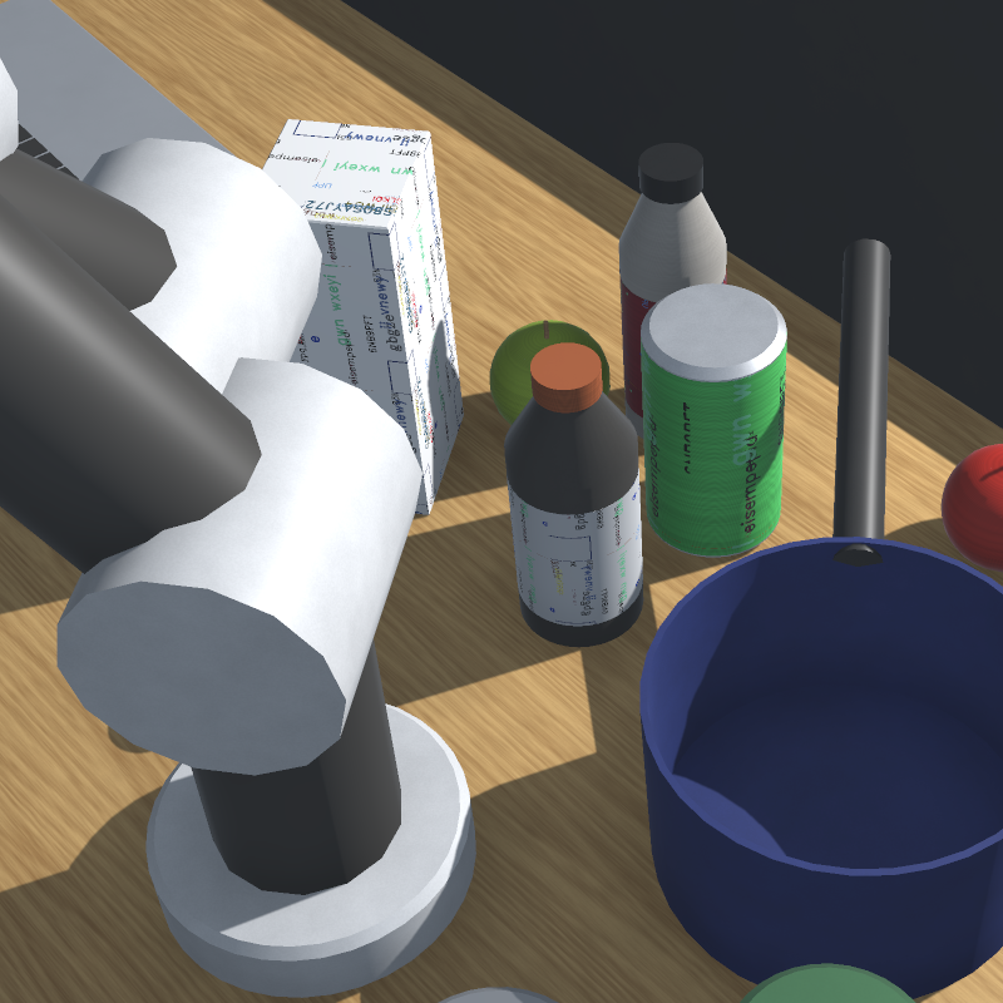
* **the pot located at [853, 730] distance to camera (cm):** 89.6
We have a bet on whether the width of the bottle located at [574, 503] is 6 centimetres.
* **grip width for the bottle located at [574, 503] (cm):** 5.6
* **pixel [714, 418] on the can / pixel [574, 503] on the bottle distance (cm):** 8
